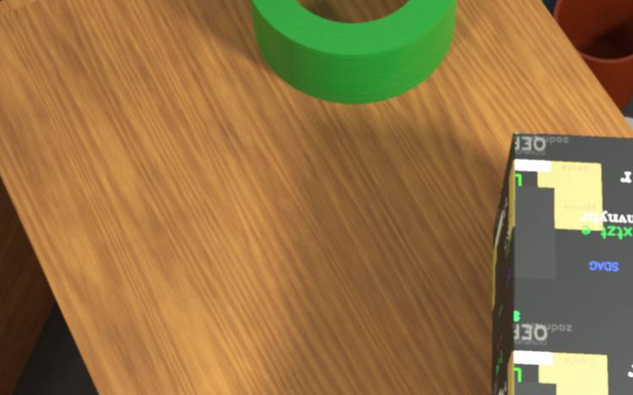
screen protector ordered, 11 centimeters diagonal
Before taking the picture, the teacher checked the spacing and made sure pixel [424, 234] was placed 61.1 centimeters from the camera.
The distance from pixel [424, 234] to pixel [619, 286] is 14.6 centimeters.
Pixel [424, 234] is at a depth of 61.1 centimeters.
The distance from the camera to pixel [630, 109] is 101.8 centimeters.
